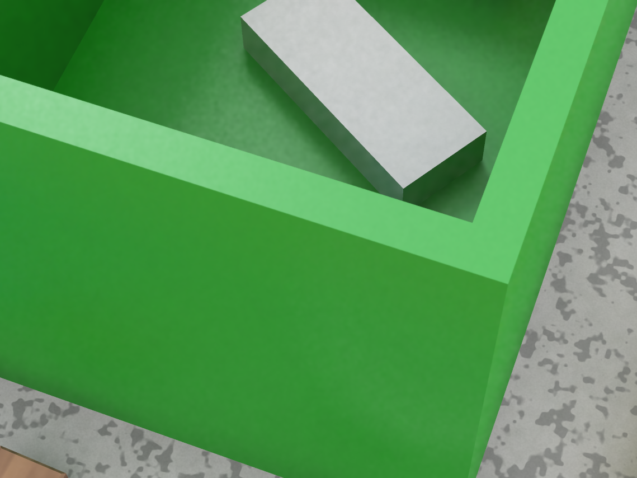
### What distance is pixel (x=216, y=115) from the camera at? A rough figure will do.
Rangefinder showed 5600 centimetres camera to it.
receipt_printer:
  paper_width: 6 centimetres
That 5600 centimetres doesn't fit this picture. I'd estimate 53 centimetres.

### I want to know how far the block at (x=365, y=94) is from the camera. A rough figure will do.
51 centimetres

